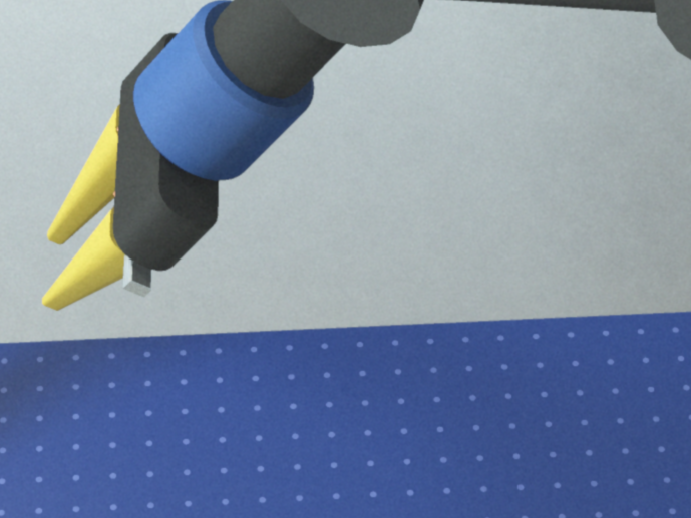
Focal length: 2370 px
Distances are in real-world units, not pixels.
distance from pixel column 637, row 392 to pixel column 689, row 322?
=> About 0.06 m.
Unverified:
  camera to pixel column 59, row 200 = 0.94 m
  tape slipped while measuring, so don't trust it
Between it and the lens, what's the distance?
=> About 1.77 m.
